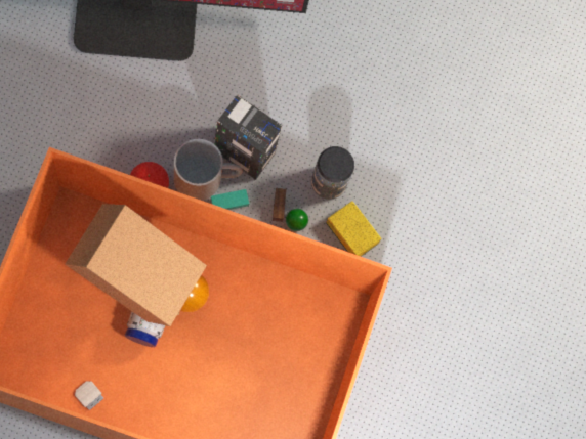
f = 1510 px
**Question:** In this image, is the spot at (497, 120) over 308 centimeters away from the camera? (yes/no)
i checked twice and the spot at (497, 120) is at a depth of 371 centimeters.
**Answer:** yes

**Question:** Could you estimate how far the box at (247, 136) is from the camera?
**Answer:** 340 centimeters

